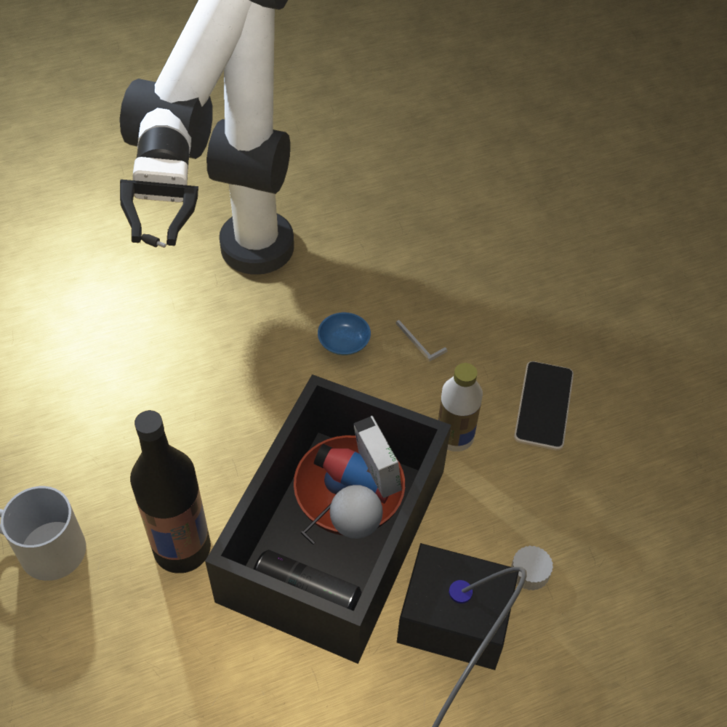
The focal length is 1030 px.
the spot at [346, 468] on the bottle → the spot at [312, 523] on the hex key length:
8 centimeters
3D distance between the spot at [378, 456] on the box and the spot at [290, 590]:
20 centimeters
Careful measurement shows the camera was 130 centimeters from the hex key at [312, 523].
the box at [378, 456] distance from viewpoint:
125 centimeters
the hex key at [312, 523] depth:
130 centimeters
